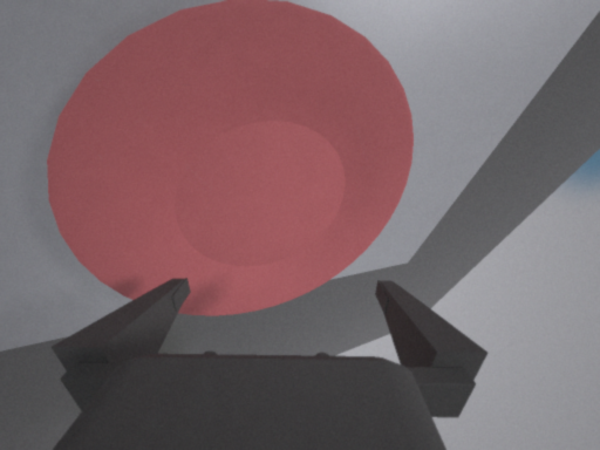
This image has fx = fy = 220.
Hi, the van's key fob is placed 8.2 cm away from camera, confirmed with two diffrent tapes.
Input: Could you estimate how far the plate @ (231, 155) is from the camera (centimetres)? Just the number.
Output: 13.9
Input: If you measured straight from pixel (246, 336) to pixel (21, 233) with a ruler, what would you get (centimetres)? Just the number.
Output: 249.6
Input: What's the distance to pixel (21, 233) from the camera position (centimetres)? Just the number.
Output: 12.7
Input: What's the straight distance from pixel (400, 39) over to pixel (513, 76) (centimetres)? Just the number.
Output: 13.8
